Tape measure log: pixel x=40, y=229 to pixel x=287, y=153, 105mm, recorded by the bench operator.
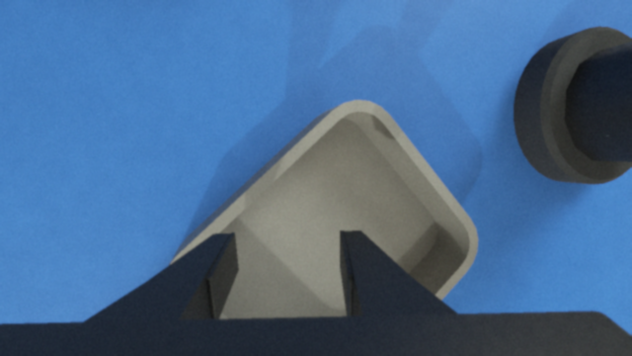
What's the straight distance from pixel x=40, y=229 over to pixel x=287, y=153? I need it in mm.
105mm

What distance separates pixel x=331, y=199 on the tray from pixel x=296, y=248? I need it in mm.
29mm

